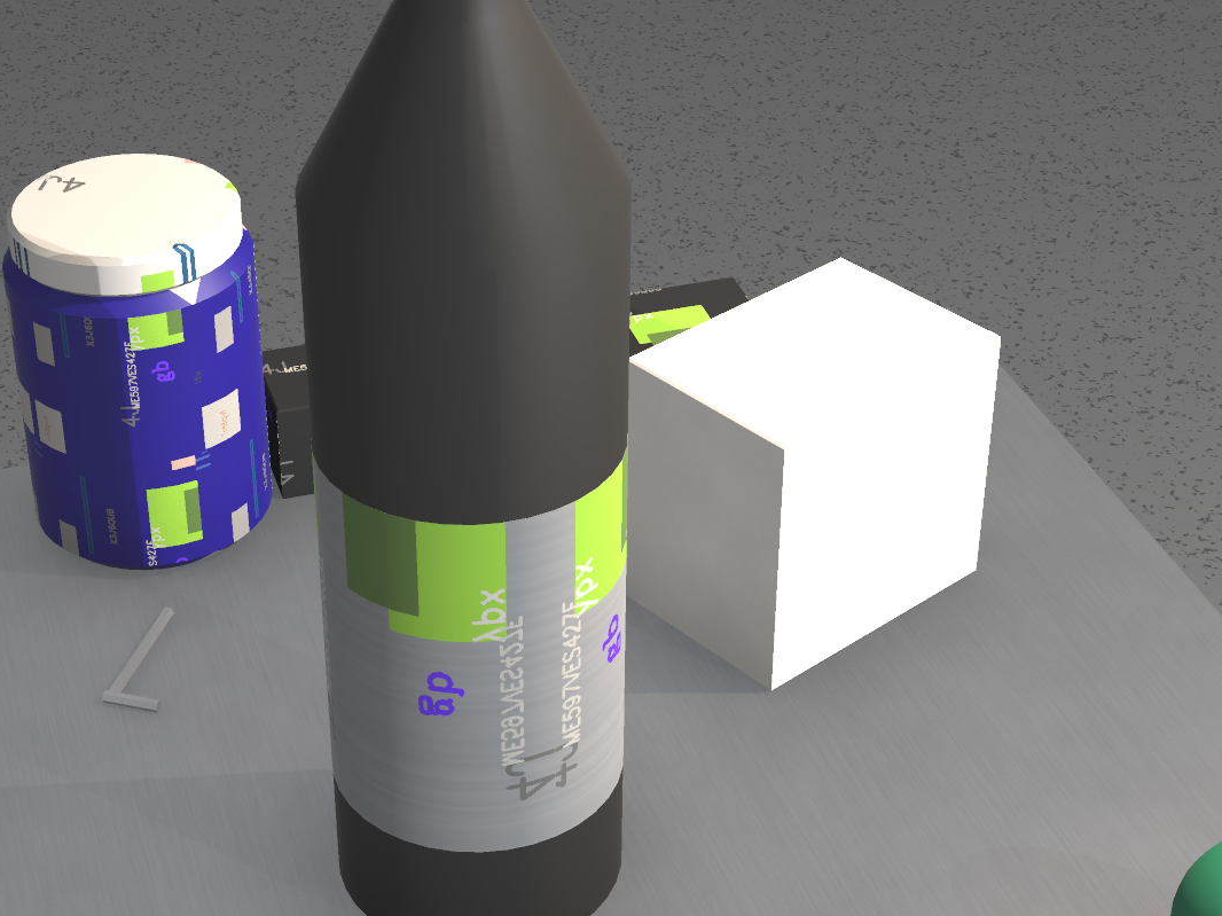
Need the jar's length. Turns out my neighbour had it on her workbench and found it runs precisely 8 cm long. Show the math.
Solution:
True size ≈ 8.0 cm, as given
Answer: 8.0 cm
